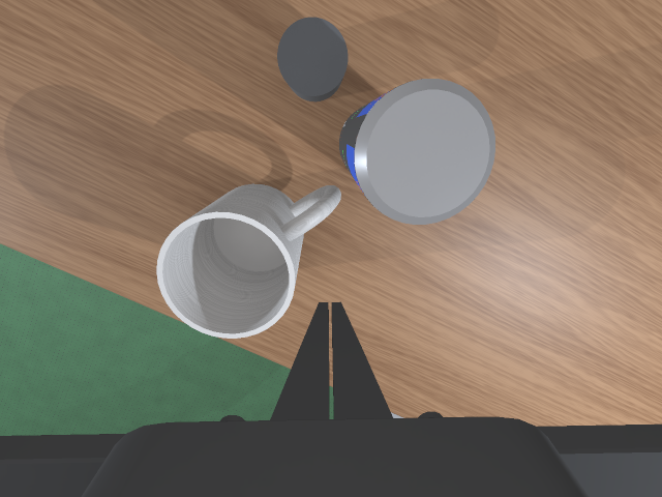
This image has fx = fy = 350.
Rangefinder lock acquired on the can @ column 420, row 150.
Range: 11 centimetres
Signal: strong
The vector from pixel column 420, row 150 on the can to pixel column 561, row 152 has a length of 16.7 centimetres.
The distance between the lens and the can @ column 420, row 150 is 11 centimetres.
